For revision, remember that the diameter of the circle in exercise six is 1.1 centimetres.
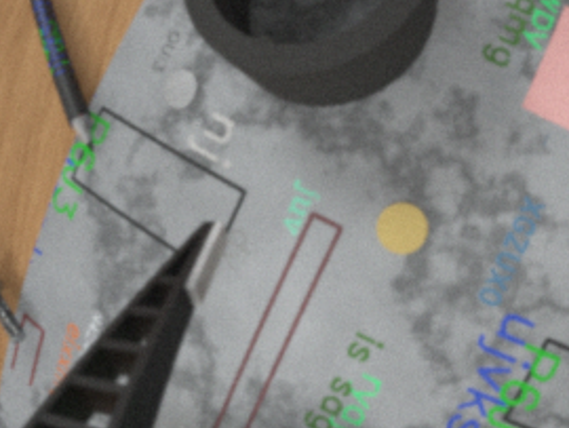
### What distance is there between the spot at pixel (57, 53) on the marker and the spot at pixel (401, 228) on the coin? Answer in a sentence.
A string stretched from the spot at pixel (57, 53) on the marker to the spot at pixel (401, 228) on the coin would measure 19.5 centimetres.

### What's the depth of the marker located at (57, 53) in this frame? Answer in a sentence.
The marker located at (57, 53) has a depth from the camera of 23.8 centimetres.

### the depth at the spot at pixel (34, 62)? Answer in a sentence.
The spot at pixel (34, 62) sits 26.1 centimetres from the camera.

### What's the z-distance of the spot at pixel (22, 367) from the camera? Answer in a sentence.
The distance from the camera to the spot at pixel (22, 367) is 25.8 centimetres.

